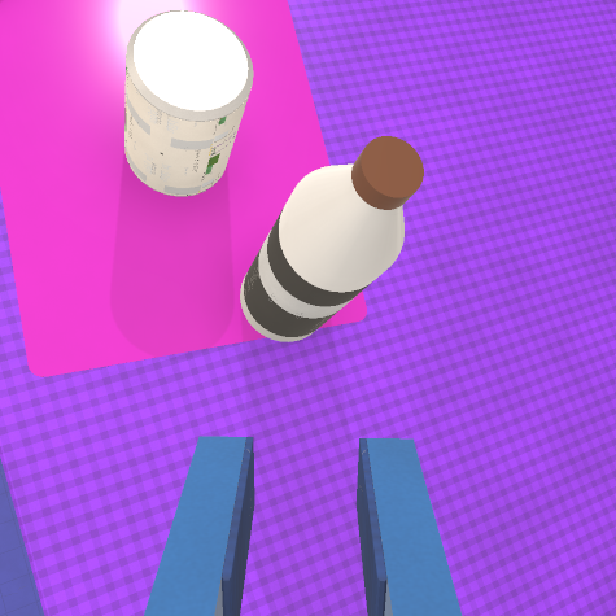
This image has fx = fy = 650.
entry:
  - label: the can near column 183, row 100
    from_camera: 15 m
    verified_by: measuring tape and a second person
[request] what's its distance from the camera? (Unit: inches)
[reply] 15 m can't be right. It looks like about 15 in.
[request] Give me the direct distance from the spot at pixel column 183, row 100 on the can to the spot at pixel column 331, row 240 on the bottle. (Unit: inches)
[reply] They're about 5 in apart.
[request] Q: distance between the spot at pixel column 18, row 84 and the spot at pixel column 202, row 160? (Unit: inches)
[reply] ~6 in
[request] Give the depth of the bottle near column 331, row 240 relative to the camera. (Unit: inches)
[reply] Somewhere near 13 in.
